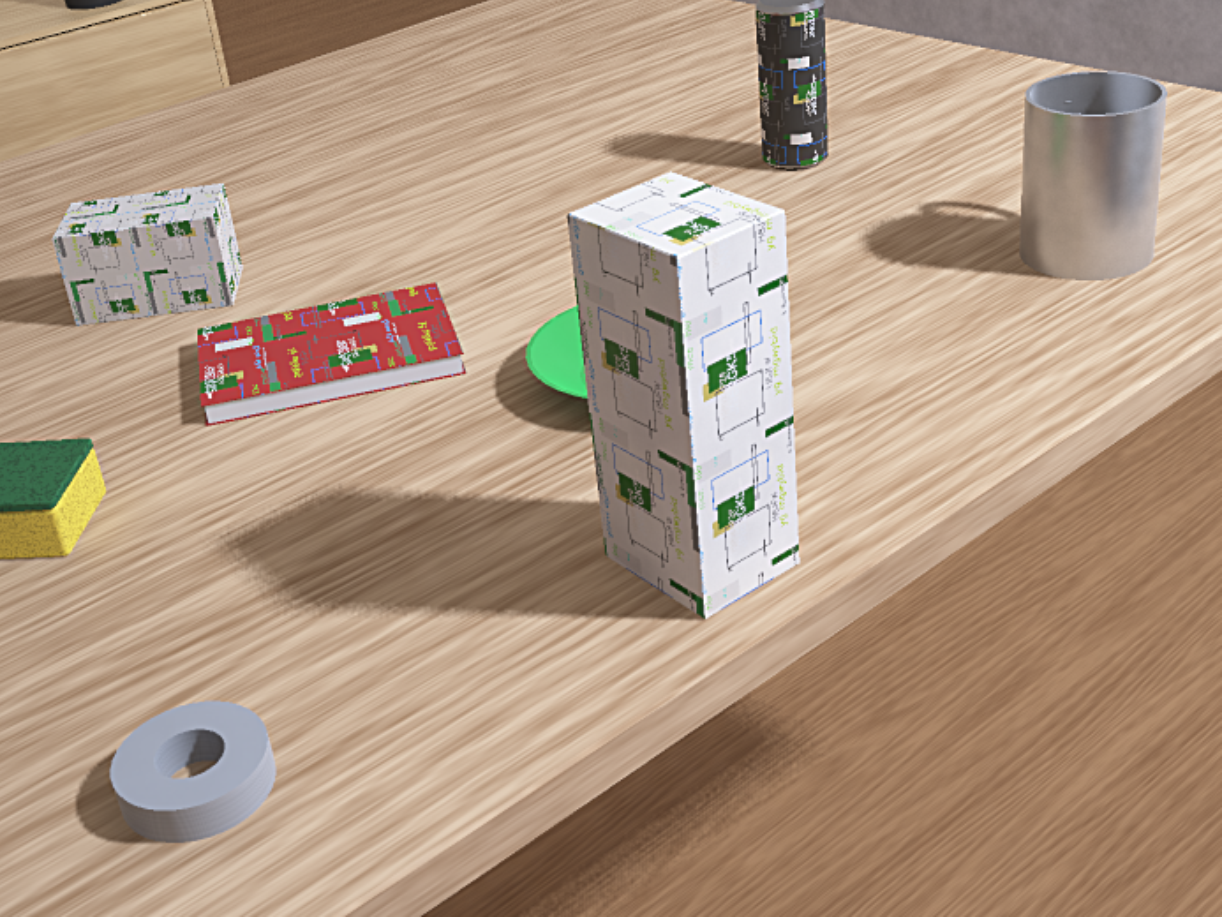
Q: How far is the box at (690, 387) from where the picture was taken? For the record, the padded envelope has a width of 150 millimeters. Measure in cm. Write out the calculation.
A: Physical span ≈ 9.9 cm
Edges: (590, 406), (790, 384)
Span in pixels = √((790 − 590)² + (406 − 384)²) = 201 px
Focal length ≈ 1570 px
Depth = focal length × physical span ÷ span in pixels = 1570 × 9.9 ÷ 201 = 77.3 cm
